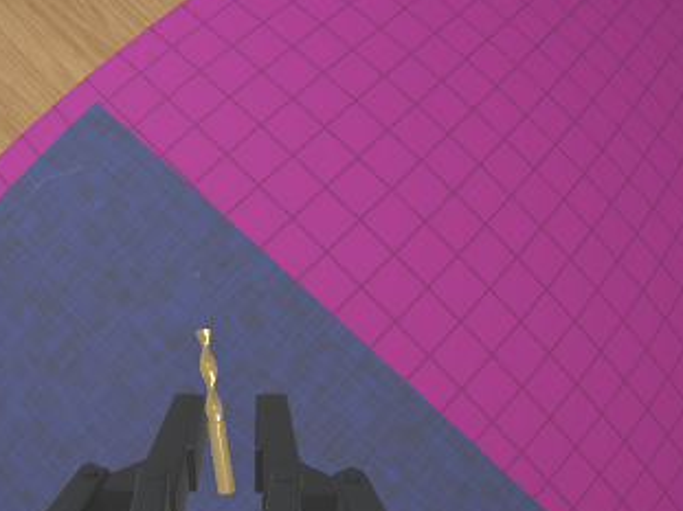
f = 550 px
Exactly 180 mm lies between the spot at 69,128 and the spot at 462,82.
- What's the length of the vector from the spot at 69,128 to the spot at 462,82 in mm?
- Taking depth into account, the spot at 69,128 and the spot at 462,82 are 180 mm apart.
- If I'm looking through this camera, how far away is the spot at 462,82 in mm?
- Measured from the camera, the spot at 462,82 is 248 mm away.
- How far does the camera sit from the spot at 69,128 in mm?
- Measured from the camera, the spot at 69,128 is 218 mm away.
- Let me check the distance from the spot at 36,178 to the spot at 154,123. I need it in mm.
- The 3D distance between the spot at 36,178 and the spot at 154,123 comes to 57 mm.
